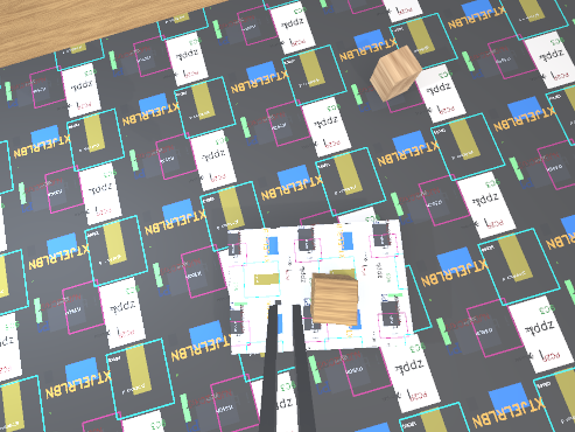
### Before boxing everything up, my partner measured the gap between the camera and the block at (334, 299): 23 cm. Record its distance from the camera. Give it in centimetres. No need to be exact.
23 cm

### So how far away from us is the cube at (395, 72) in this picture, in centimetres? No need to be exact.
30 cm

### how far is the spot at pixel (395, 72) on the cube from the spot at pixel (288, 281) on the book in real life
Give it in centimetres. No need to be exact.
31 cm

